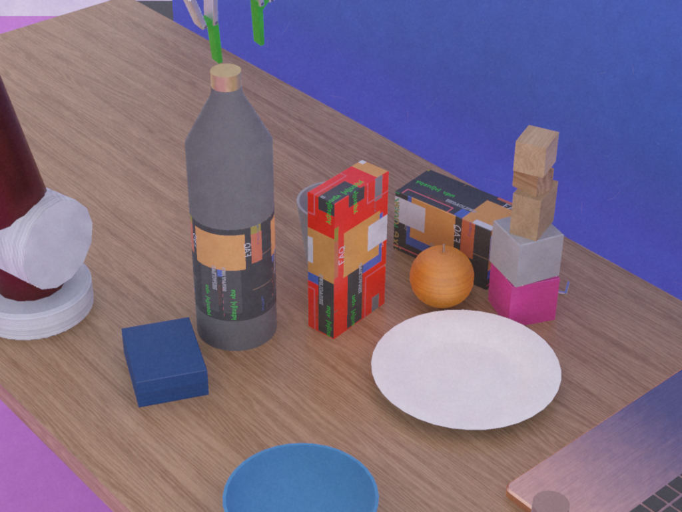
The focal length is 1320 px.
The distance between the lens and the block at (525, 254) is 1.4 metres.
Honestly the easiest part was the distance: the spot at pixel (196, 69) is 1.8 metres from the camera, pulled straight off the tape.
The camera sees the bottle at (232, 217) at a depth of 1.21 metres.
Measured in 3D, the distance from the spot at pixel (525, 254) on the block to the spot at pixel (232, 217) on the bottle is 0.29 metres.
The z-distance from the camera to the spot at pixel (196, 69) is 1.8 metres.
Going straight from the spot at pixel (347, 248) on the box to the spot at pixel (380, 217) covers 0.05 metres.
